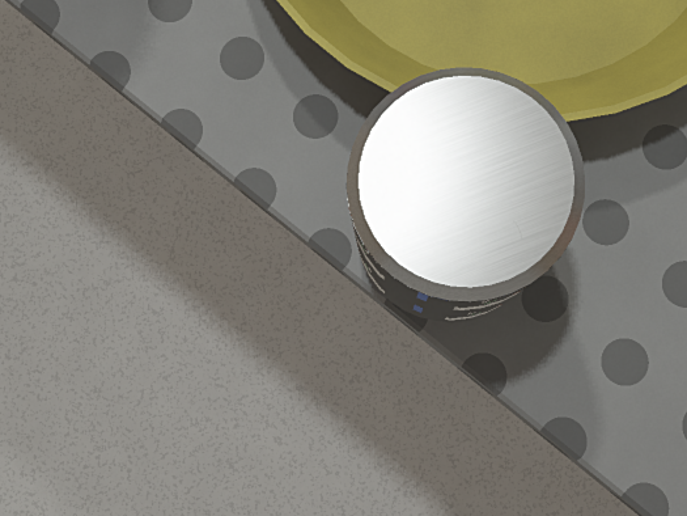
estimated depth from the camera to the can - 32.2 centimetres
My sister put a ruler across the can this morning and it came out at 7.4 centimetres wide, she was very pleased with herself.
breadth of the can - 7.4 centimetres
